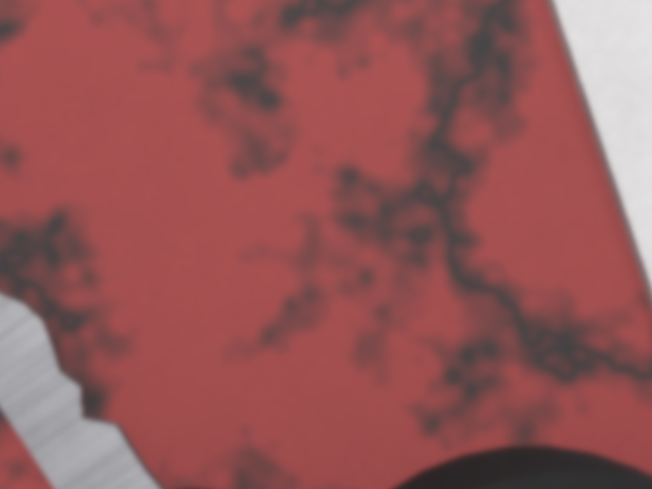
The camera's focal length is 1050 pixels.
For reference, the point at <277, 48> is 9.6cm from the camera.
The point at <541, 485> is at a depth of 7.6cm.
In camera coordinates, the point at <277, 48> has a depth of 9.6cm.
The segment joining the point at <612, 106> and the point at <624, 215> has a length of 1cm.
